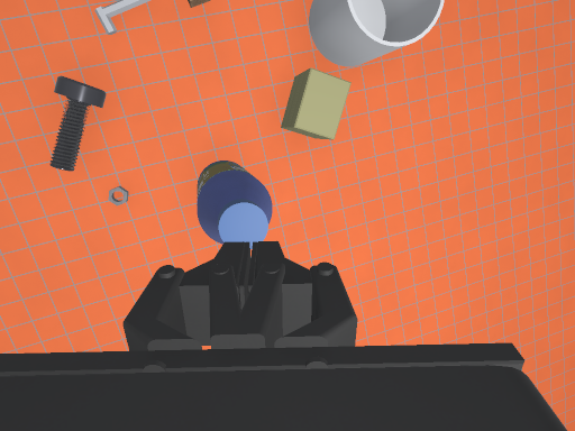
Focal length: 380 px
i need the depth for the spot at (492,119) 17.5 inches
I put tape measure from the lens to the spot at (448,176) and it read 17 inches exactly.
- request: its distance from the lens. 17 inches
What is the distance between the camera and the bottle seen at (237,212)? 8.5 inches
